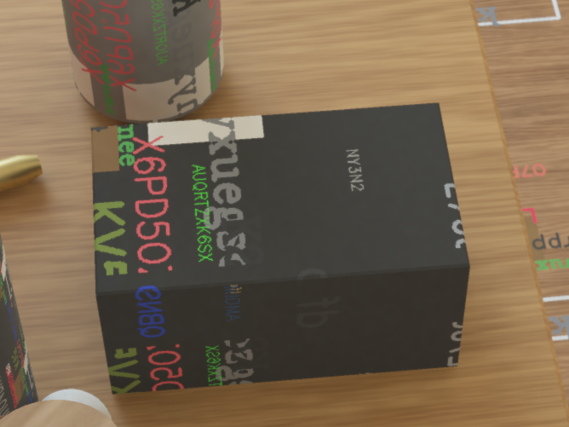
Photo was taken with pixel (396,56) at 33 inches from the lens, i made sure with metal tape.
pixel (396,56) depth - 33 inches
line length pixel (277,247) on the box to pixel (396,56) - 8 inches
